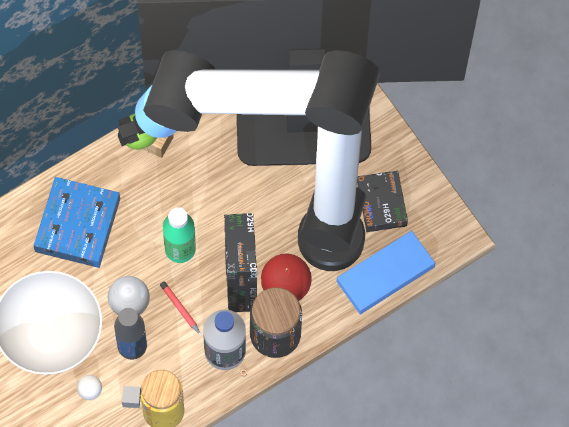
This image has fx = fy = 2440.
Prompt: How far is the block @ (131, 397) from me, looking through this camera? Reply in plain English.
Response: 3.83 m, roughly.

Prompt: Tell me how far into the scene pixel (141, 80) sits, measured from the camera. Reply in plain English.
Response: It's roughly 4.66 m from the lens.

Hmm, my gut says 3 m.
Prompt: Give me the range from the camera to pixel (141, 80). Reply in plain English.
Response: Its depth is about 4.66 m.

